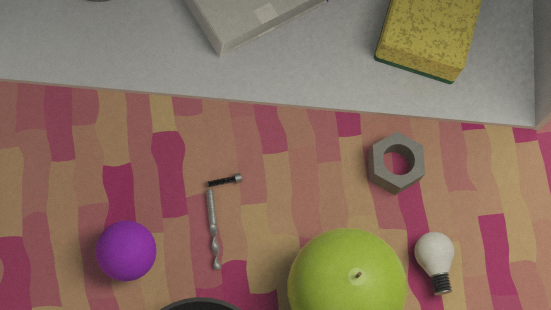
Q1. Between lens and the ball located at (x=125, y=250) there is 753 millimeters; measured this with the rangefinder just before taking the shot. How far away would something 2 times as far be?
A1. 1506 millimeters

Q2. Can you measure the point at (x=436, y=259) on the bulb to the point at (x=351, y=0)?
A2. 220 millimeters

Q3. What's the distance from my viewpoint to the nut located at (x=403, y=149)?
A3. 830 millimeters

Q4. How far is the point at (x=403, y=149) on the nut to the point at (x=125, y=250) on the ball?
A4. 225 millimeters

